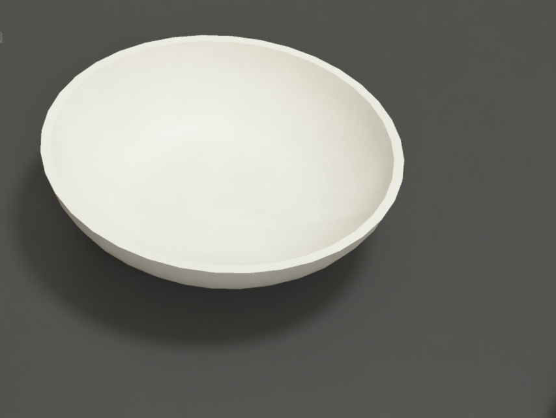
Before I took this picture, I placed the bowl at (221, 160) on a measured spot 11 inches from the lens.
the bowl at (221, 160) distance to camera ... 11 inches.
